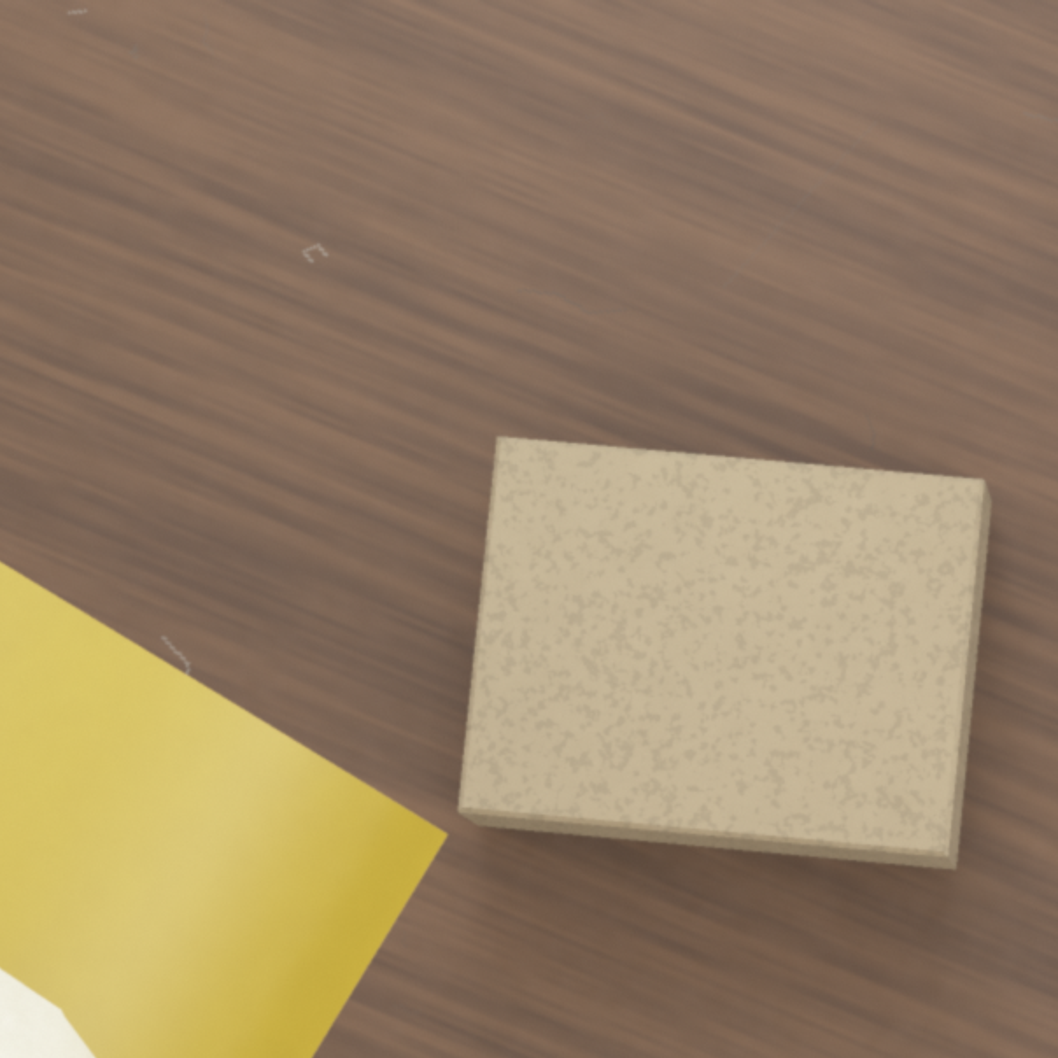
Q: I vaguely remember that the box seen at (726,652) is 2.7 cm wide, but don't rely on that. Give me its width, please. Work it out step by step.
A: Depth ≈ 97.8 cm
Endpoints: (476, 629), (975, 675)
Apparent size = √((975 - 476)² + (675 - 629)²) = 501 px
Focal length ≈ 6310 px
Real size = depth × apparent size / focal length = 97.8 × 501 / 6310 = 7.8 cm
